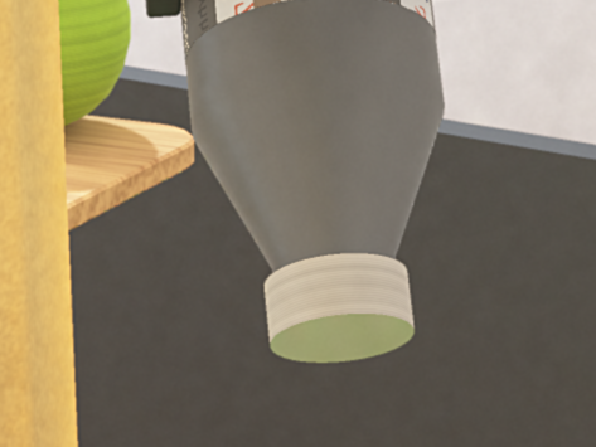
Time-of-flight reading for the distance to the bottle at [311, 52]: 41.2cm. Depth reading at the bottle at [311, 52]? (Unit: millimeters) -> 412 millimetres
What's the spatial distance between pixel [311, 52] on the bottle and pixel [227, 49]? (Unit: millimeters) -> About 15 millimetres
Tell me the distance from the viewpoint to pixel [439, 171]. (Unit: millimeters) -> About 796 millimetres
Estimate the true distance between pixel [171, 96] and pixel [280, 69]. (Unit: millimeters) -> About 440 millimetres
